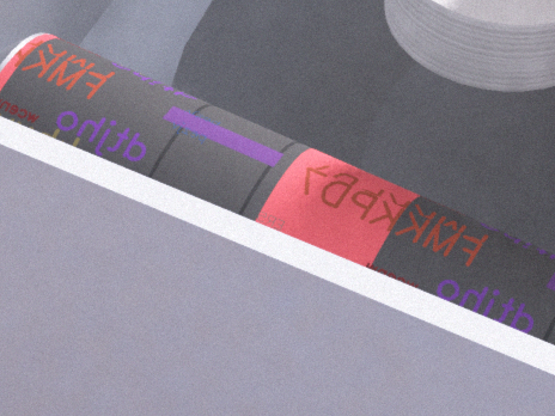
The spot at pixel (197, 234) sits 372mm from the camera.
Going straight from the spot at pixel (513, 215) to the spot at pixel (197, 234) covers 229mm.
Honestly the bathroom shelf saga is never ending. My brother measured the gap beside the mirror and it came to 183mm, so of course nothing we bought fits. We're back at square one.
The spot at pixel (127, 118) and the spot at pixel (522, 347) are 143mm apart.
